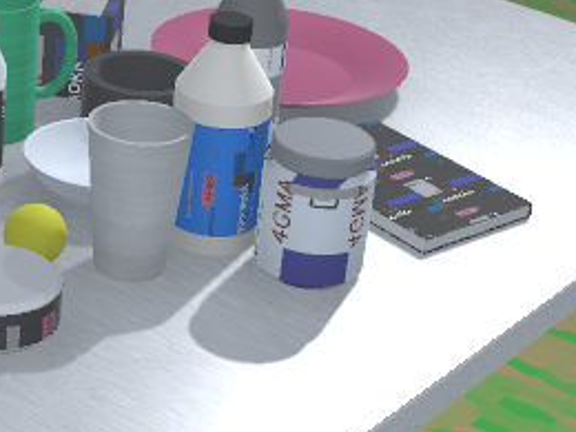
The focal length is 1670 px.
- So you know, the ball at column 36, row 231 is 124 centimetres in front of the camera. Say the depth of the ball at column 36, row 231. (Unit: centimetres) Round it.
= 124
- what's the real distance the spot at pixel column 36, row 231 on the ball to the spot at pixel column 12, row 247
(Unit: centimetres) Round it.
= 3
